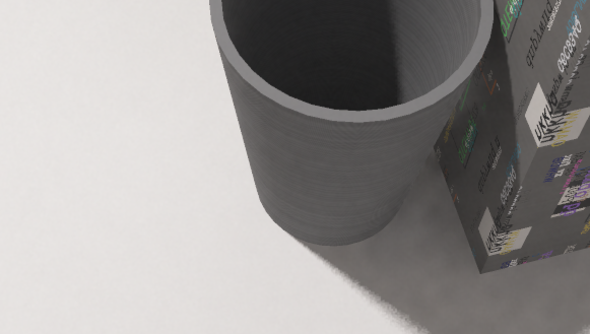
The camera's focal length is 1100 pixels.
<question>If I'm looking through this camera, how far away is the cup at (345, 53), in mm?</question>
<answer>331</answer>
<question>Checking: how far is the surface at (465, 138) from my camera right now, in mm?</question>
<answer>319</answer>
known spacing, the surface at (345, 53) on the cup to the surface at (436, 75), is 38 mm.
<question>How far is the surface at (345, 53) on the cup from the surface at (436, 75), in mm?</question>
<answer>38</answer>
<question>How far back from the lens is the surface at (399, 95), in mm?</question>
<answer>347</answer>
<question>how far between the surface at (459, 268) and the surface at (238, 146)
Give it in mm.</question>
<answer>83</answer>
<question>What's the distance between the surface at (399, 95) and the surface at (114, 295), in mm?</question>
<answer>109</answer>
